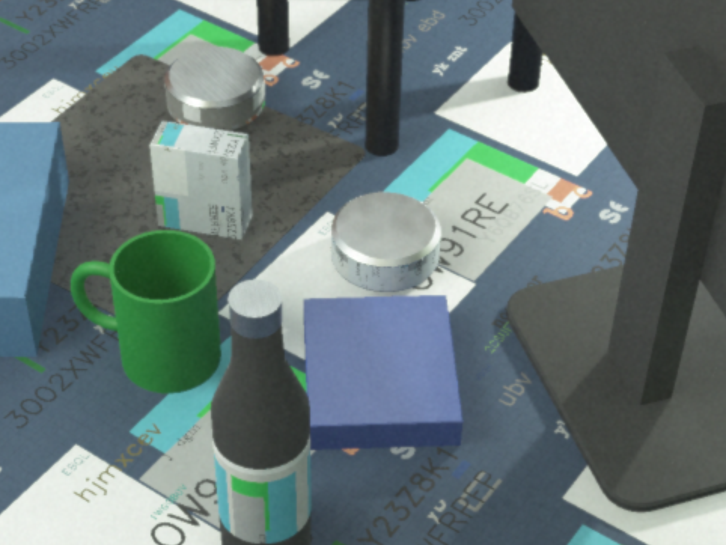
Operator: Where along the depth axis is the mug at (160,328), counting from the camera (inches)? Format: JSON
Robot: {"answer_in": 42.7}
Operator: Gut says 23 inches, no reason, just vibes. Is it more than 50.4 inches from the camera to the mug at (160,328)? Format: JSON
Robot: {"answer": false}
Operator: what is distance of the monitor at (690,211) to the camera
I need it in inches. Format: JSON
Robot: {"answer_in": 39}
